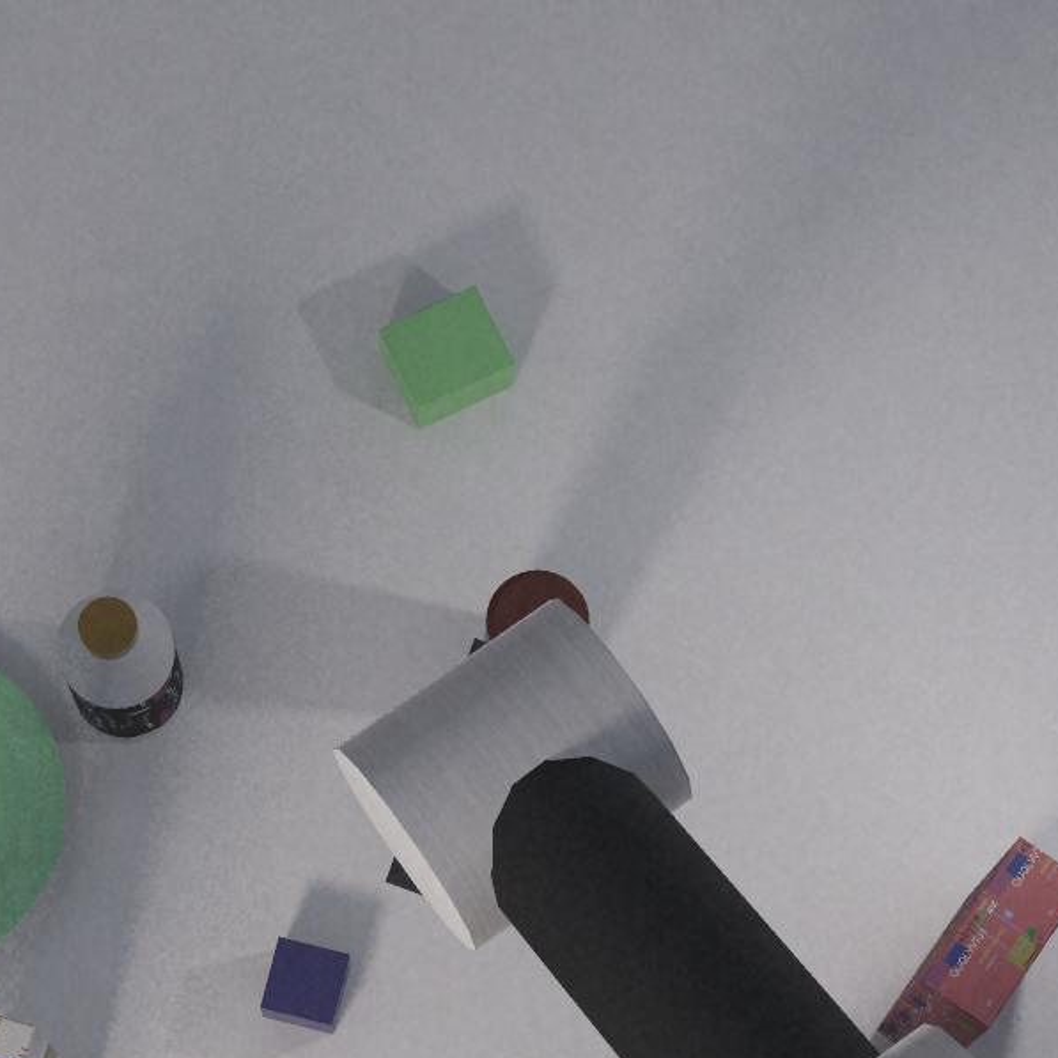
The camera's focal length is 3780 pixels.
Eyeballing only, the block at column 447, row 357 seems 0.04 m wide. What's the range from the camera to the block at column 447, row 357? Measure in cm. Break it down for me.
Actual span ≈ 6.2 cm
Opposite edges: (395, 381), (498, 333)
Span in the image = √((498 - 395)² + (381 - 333)²) = 114 px
Distance from the camera = focal length · actual span / span in the image = 3780 · 6.2 / 114 = 205.6 cm
